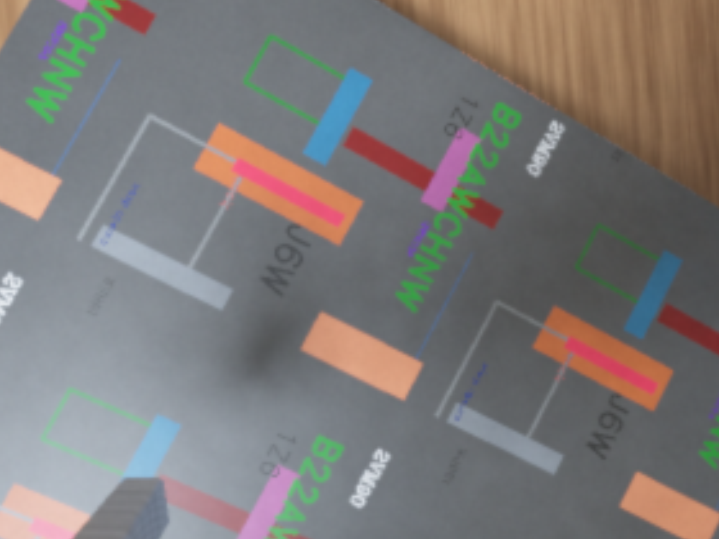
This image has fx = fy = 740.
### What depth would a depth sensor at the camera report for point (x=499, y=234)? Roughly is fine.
I'd estimate 18 cm.

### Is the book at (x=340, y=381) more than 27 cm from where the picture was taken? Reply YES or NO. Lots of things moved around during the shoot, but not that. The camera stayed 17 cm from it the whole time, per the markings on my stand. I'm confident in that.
NO.

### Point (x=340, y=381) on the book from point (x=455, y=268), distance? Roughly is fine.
I get 4 cm.

